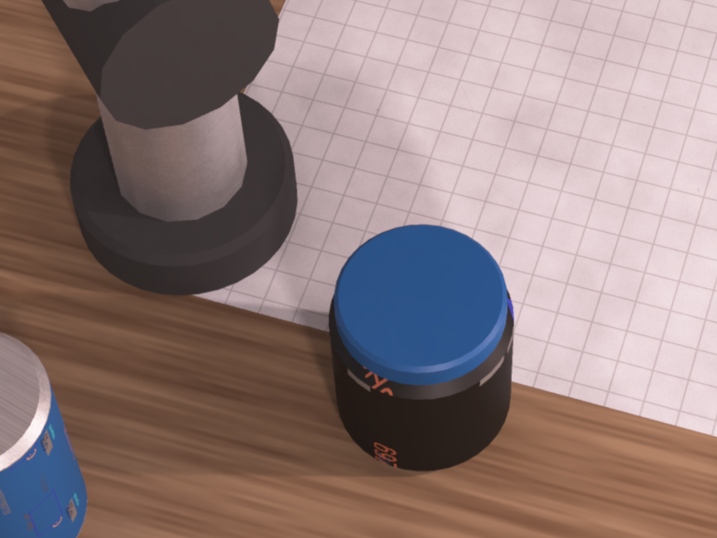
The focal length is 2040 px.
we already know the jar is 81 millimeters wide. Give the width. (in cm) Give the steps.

Actual size ~ 8.1 cm, as given
There's nothing to calculate: the width is 8.1 cm.
